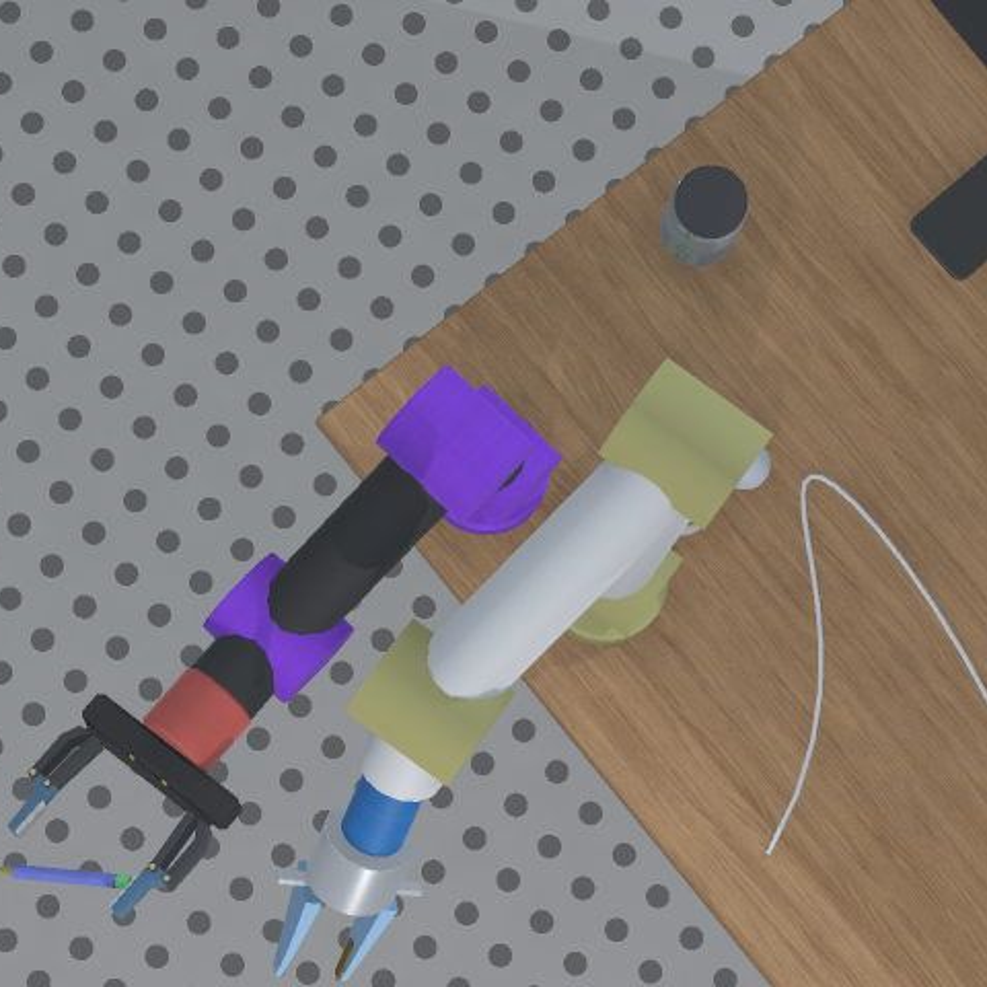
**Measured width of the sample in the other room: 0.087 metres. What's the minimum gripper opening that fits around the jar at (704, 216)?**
roughly 0.06 metres

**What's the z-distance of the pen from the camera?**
3.07 metres from the camera.

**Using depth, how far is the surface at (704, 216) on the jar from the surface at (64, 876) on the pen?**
About 0.79 metres apart.

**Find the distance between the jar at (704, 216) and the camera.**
3.35 metres from the camera.

